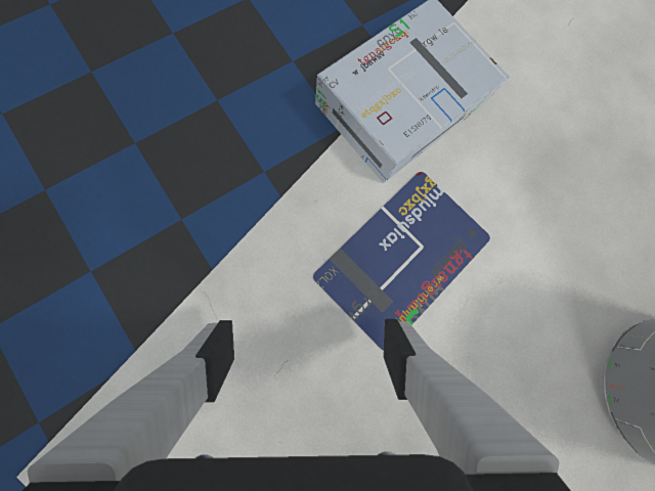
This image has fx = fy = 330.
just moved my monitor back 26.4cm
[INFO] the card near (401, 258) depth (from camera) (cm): 17.6
